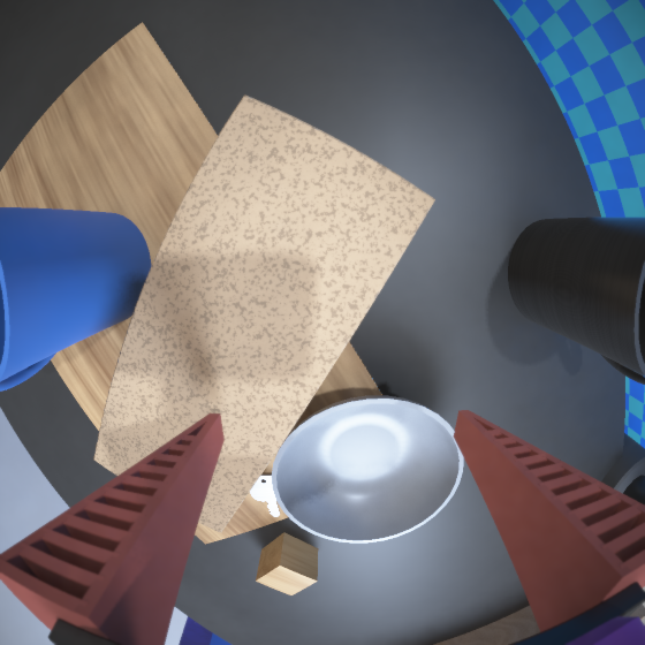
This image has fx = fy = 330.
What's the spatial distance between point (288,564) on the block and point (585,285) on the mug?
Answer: about 26.9 cm
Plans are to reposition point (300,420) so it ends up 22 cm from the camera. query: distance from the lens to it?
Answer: about 21 cm
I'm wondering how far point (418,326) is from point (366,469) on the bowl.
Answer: about 10.5 cm
